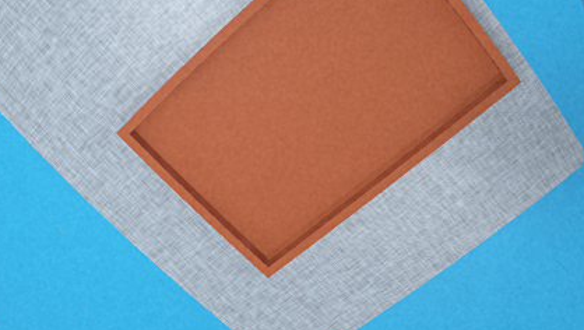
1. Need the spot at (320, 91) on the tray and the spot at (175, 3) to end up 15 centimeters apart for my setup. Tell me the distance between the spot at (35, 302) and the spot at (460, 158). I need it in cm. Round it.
43 centimeters
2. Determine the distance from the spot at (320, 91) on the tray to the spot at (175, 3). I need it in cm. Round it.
13 centimeters
